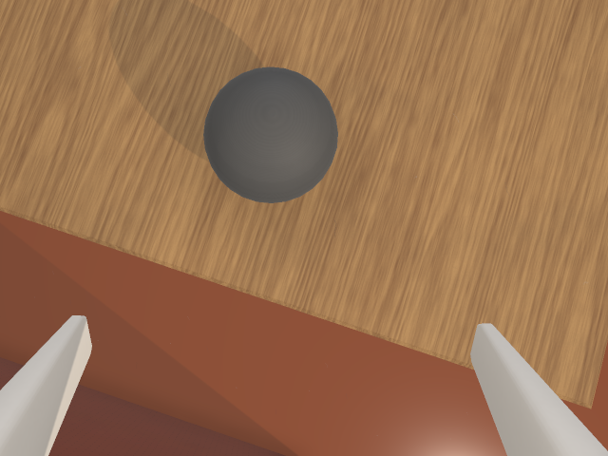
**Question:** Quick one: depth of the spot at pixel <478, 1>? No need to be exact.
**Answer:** 29 cm

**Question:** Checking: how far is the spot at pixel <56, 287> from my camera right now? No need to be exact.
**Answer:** 102 cm

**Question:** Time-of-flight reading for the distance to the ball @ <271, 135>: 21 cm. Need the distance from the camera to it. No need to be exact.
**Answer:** 21 cm

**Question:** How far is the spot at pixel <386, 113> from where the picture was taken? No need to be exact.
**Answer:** 28 cm

